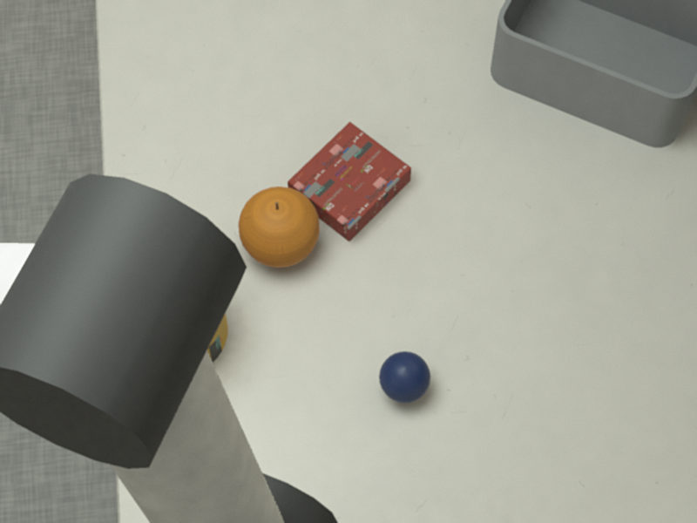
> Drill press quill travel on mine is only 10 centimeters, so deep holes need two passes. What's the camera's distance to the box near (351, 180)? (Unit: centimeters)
129.2 centimeters.
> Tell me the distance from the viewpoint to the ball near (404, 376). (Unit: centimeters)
118.9 centimeters.
